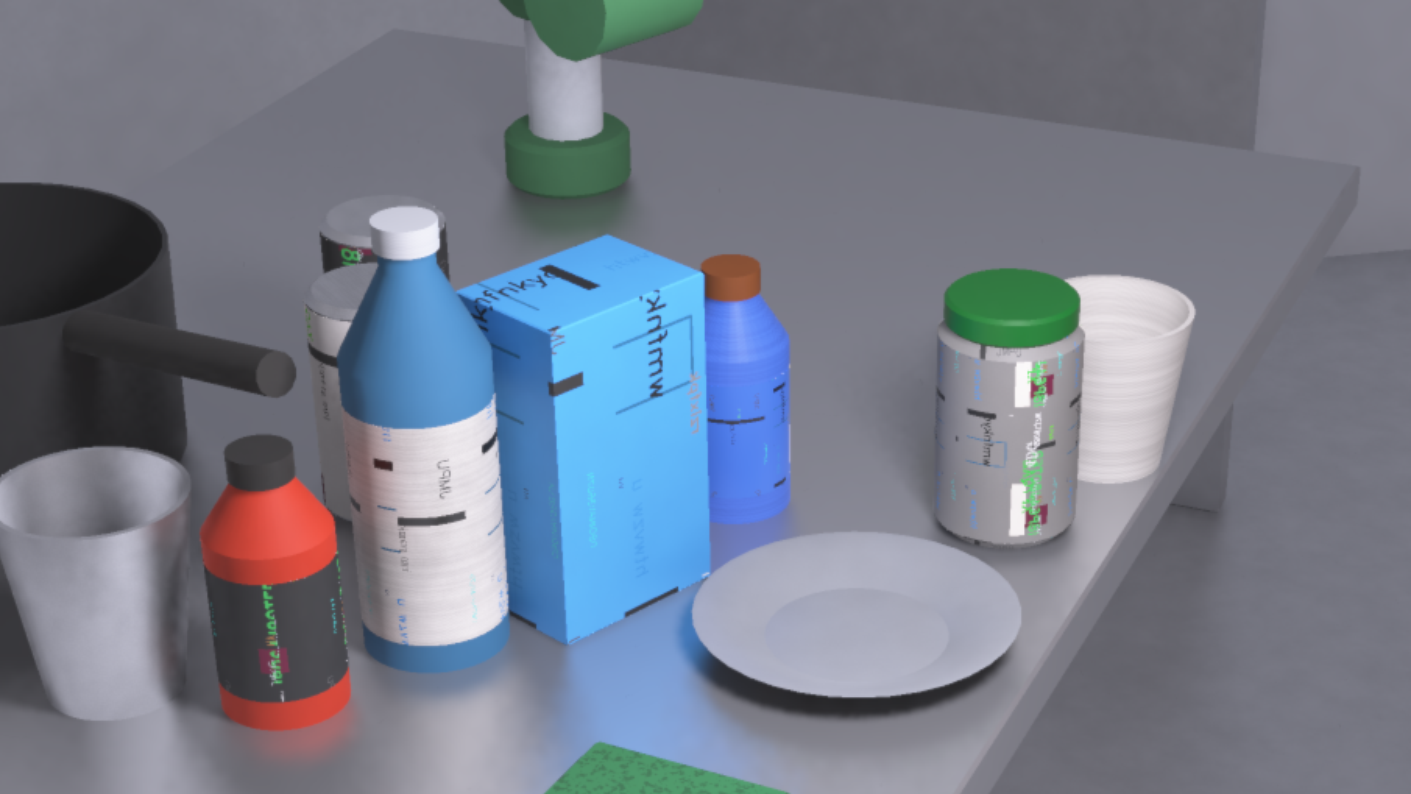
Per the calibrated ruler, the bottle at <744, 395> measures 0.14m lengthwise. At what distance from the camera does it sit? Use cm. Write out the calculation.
True span ≈ 14.0 cm, as given
Opposite edges: (743, 255), (752, 522)
Span in the image = sqrt((752 - 743)^2 + (522 - 255)^2) = 267 px
Focal length ≈ 2850 px
Distance = focal length * true span / span in the image = 2850 * 14.0 / 267 = 149.4 cm
